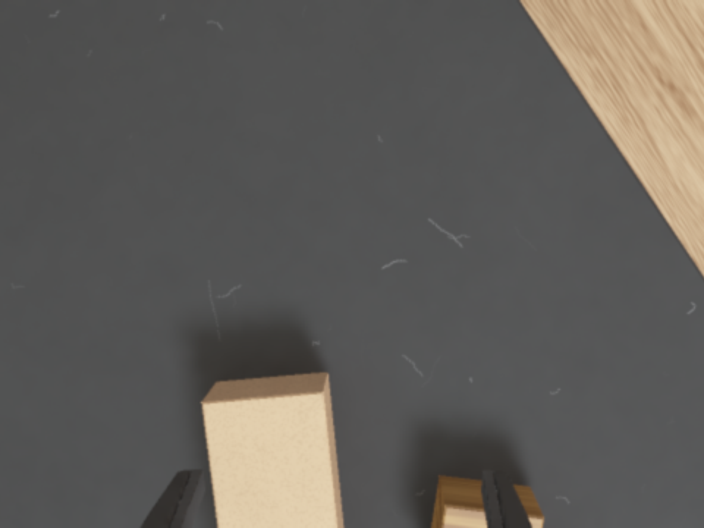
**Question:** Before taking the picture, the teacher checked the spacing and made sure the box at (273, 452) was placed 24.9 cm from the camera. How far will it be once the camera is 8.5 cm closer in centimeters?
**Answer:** 16.4

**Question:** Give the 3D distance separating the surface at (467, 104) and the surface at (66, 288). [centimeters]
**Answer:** 15.6

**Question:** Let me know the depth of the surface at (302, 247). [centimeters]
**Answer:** 26.2

